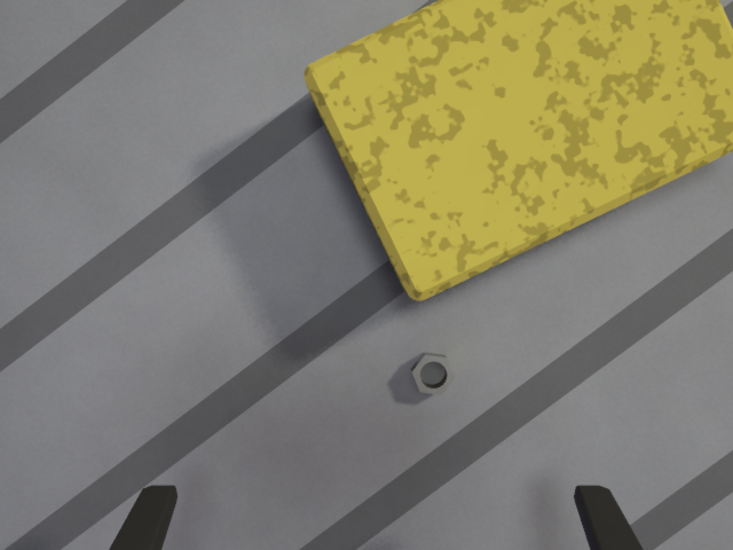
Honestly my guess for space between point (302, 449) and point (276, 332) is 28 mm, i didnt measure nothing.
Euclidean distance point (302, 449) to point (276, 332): 32 mm.
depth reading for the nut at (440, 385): 168 mm.
